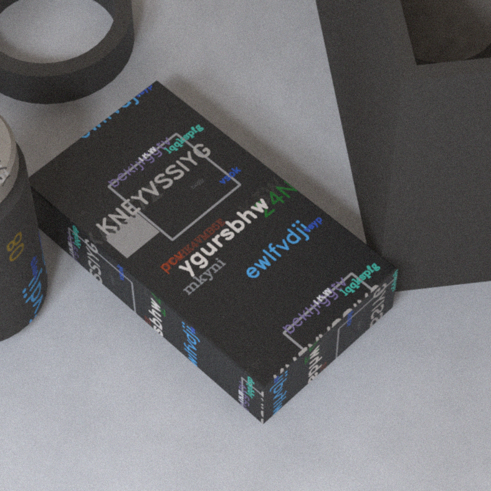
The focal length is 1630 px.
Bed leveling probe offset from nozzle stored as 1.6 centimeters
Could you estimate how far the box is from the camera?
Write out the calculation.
True span ≈ 10.1 cm
Opposite edges: (143, 319), (272, 171)
Apparent span = √((272 - 143)² + (319 - 171)²) = 196 px
Depth = focal length × true span / apparent span = 1630 × 10.1 / 196 = 84.0 cm
